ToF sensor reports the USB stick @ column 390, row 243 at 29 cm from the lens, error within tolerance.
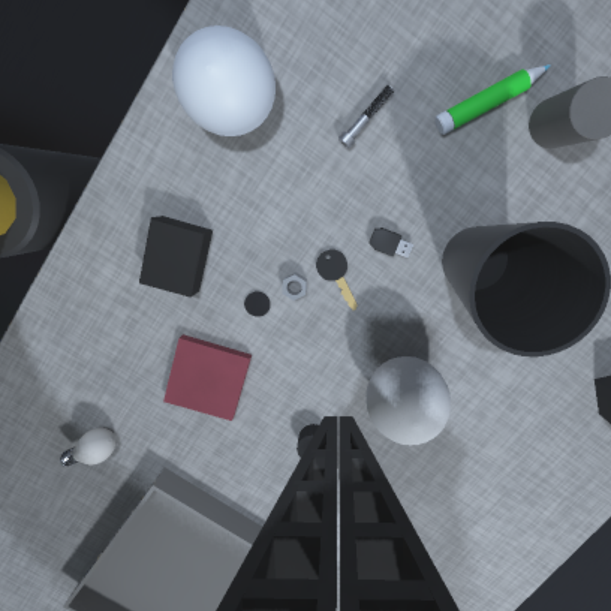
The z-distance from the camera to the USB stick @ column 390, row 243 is 29 cm.
